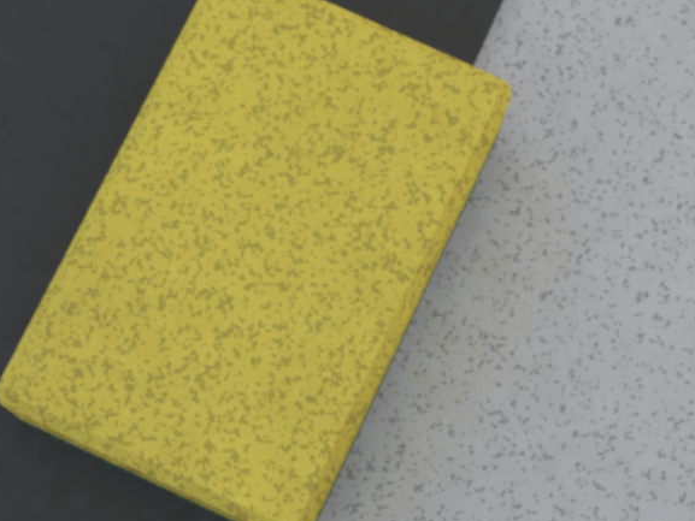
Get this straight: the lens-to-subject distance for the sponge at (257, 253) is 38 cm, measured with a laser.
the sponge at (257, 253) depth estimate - 38 cm
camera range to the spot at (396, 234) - 38.2 cm
